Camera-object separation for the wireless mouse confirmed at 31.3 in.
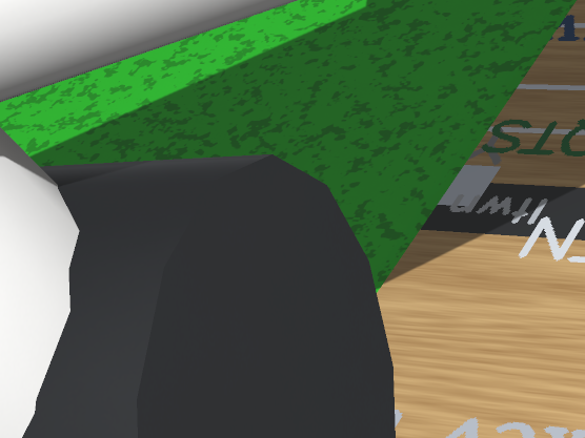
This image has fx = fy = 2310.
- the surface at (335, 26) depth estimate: 33.7 in.
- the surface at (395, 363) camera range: 26.6 in.
